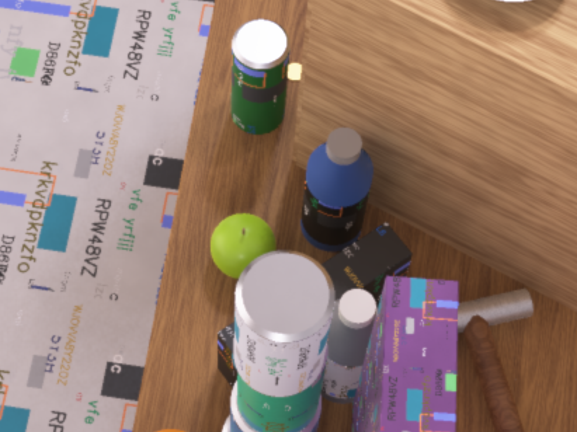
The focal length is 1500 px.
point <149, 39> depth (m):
2.489
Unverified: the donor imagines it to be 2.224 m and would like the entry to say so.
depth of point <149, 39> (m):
2.489
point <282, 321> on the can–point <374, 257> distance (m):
0.357
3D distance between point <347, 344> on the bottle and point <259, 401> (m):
0.144
